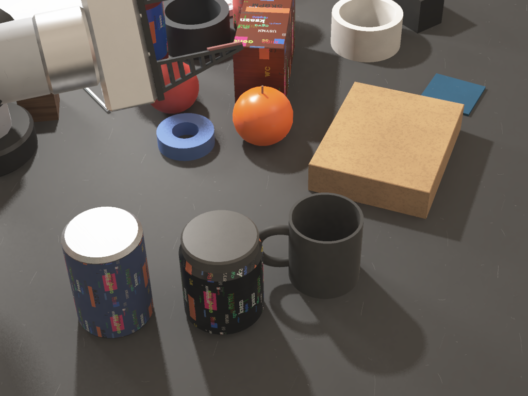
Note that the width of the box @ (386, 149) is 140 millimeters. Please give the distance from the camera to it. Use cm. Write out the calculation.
True span ~ 14.0 cm (your figure)
Endpoints: (326, 132), (447, 162)
Apparent span = sqrt((447 - 326)**2 + (162 - 132)**2) = 125 px
Focal length ~ 920 px
Depth = focal length * true span / apparent span = 920 * 14.0 / 125 = 103.0 cm
